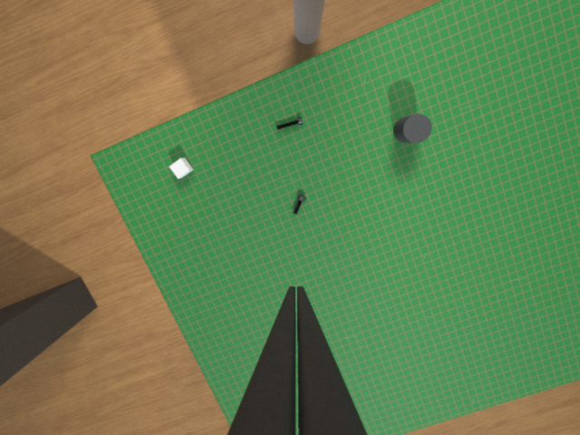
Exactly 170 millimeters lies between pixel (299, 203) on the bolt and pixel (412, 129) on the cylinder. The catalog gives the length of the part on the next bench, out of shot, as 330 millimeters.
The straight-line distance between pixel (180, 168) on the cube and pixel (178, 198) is 49 millimeters.
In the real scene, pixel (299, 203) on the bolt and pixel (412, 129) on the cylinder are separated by 170 millimeters, point to point.
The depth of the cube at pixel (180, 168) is 448 millimeters.
